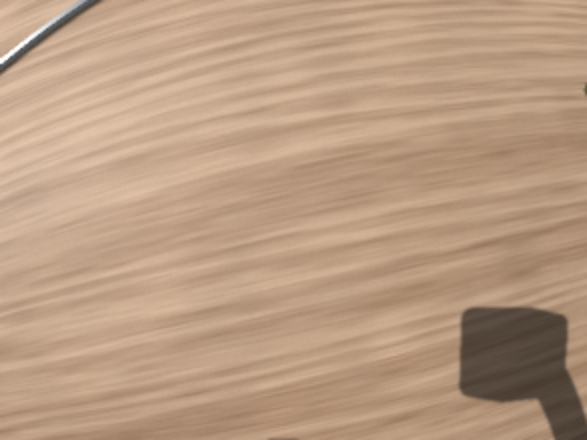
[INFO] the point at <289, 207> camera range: 128 millimetres
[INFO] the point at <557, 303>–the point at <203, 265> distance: 122 millimetres
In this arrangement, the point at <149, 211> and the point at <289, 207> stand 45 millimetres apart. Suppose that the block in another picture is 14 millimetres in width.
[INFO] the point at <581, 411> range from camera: 147 millimetres
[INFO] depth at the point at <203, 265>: 137 millimetres
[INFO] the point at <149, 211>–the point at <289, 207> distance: 45 millimetres
